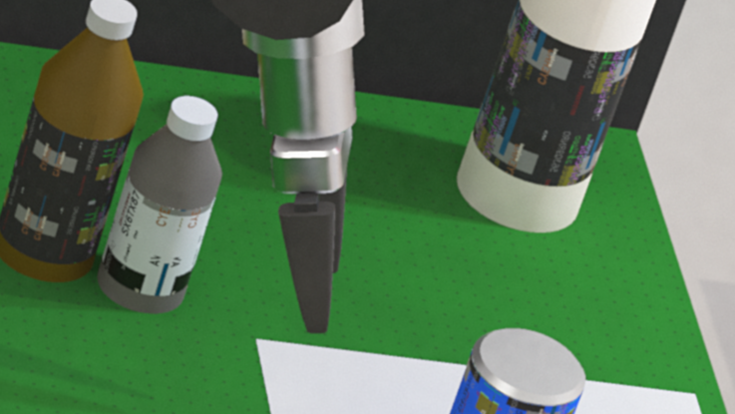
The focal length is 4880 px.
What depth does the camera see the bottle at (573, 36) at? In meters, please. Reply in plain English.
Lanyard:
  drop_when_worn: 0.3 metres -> That's 3.28 metres.
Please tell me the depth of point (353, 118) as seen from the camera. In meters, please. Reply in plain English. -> About 2.97 metres from the camera.
